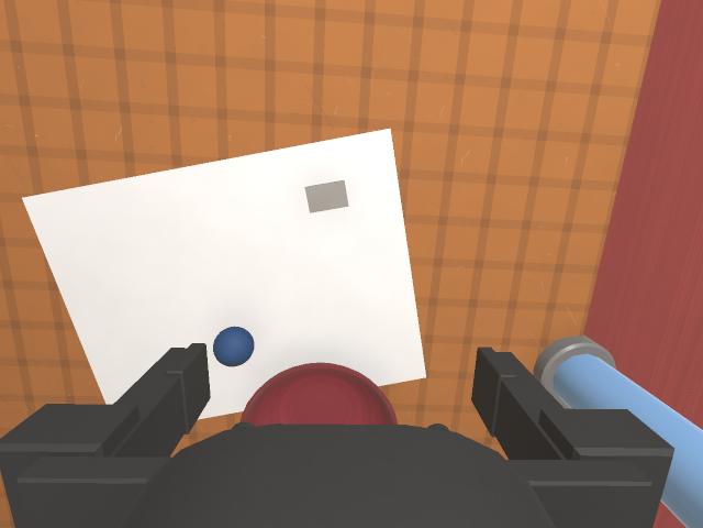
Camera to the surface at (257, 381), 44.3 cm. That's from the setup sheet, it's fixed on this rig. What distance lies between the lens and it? It's 44.3 cm away.
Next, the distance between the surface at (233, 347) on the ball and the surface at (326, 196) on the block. 19.2 cm
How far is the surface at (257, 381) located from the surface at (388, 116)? 35 cm
